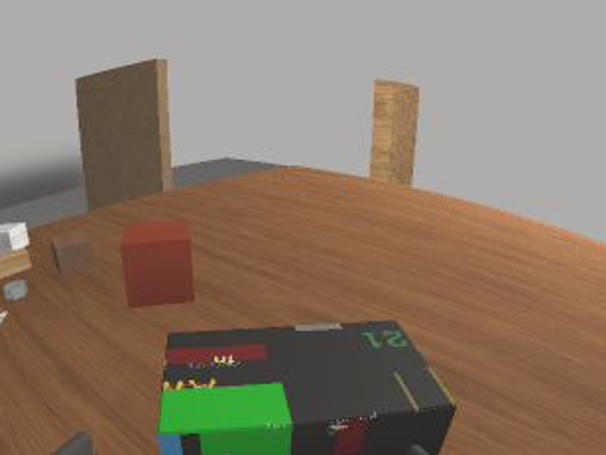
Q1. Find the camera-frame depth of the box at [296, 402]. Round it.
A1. About 5 inches

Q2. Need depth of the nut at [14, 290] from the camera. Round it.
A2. About 10 inches

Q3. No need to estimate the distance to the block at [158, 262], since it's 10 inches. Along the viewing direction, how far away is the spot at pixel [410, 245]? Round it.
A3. About 16 inches

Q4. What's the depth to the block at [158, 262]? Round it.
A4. 10 inches

